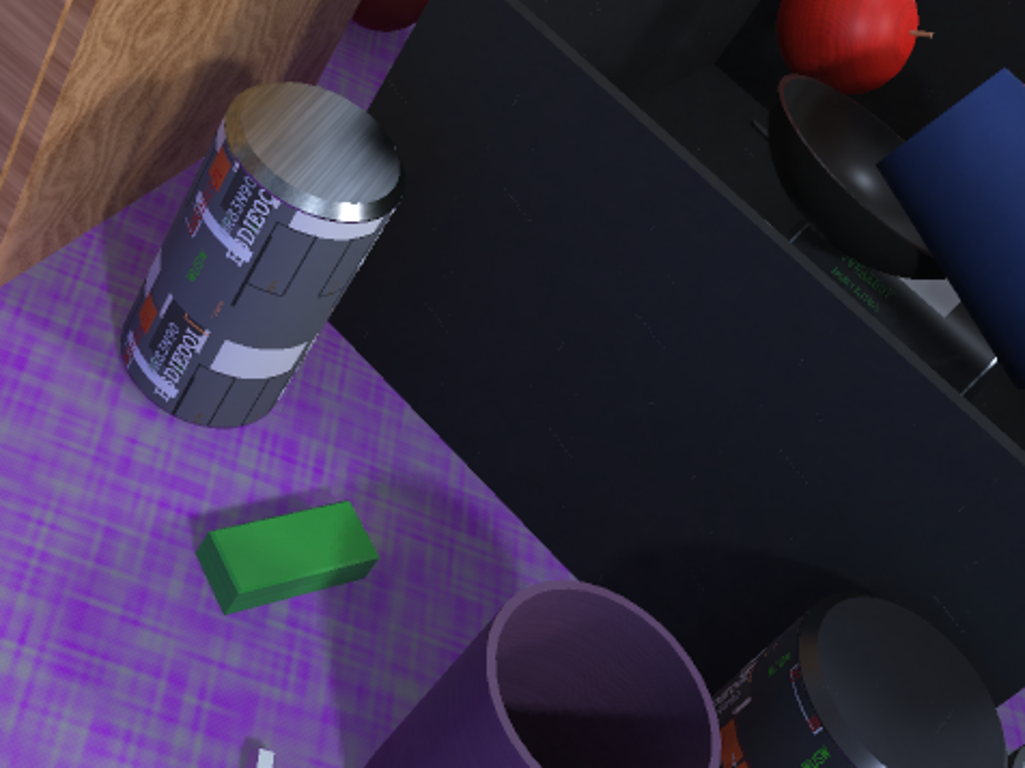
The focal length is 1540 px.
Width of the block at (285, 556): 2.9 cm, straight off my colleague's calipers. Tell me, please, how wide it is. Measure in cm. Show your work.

Actual size ≈ 2.9 cm (from the question)
Answer: 2.9 cm
